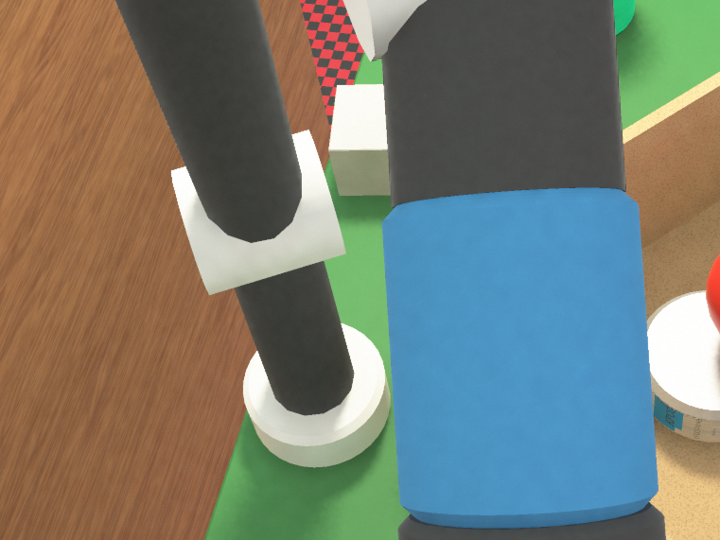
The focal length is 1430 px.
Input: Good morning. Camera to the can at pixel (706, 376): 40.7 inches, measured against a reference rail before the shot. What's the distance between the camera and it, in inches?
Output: 40.7 inches, as you mentioned.
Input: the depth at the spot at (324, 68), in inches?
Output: 115.4 inches from the camera.
